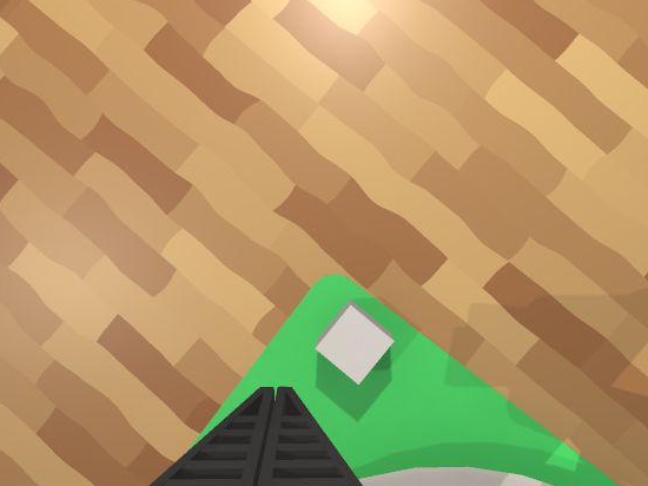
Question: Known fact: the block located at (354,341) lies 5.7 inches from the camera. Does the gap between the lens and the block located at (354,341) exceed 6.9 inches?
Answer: no

